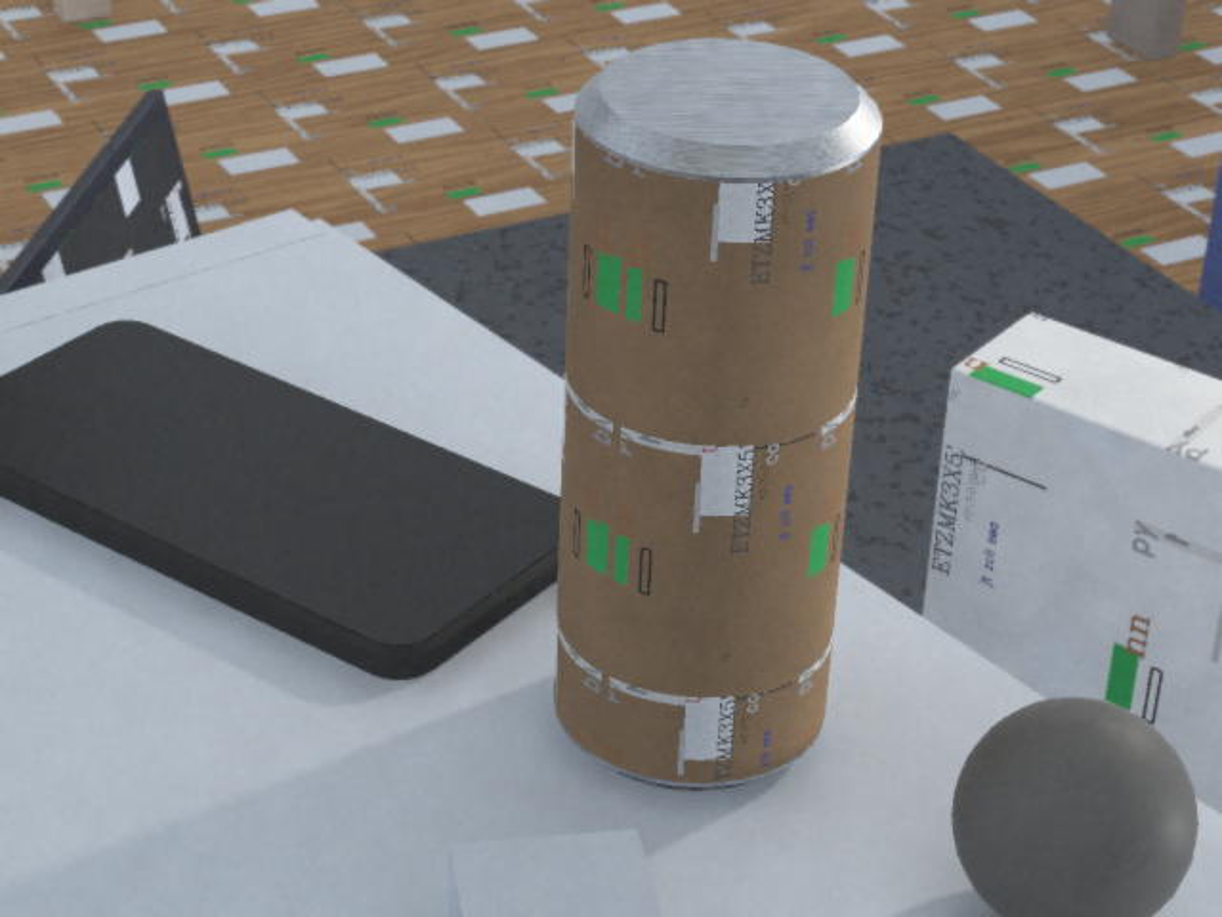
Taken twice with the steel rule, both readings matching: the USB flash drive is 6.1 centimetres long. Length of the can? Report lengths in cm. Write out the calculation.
Distance ~ 50.2 cm
Edges: (702, 790), (730, 38)
Apparent size = sqrt((730 - 702)**2 + (790 - 38)**2) = 753 px
Focal length ~ 2750 px
True size = distance * apparent size / focal length = 50.2 * 753 / 2750 = 13.7 cm
